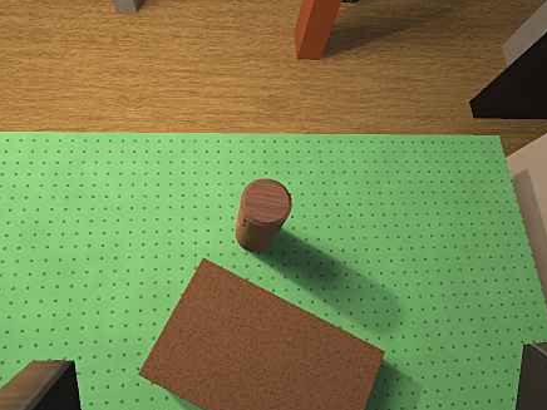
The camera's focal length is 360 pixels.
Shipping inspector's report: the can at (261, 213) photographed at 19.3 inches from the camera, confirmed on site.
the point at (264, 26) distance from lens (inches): 96.4
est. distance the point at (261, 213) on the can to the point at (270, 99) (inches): 74.8
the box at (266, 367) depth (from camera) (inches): 20.9
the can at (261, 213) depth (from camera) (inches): 19.3
